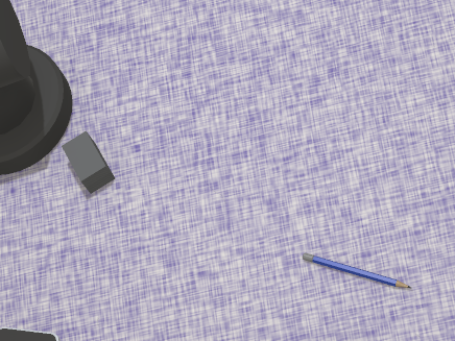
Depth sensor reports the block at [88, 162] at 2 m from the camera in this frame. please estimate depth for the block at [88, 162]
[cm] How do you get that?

Distance from the camera ≈ 200.0 cm (given)
There's nothing to calculate: the depth is 200.0 cm.
